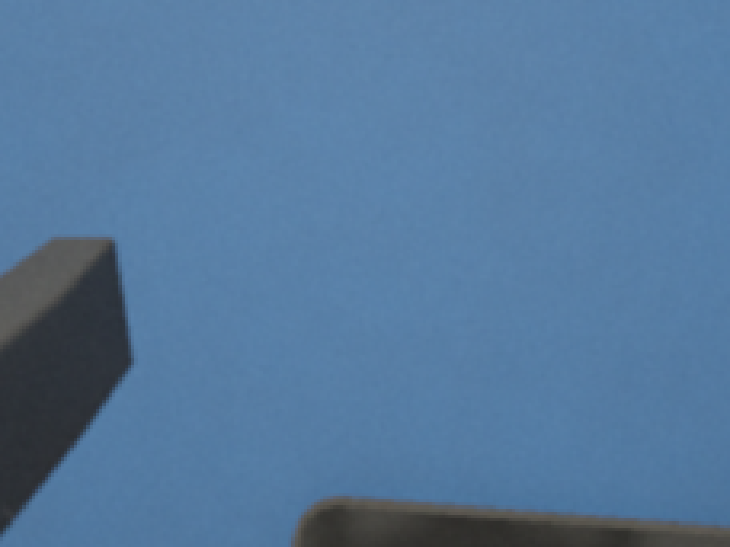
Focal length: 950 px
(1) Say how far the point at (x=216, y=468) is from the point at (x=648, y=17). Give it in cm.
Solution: 16.8 cm
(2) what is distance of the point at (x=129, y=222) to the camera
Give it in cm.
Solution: 26.5 cm
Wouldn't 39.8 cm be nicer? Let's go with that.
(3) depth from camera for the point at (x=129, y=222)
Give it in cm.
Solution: 26.5 cm
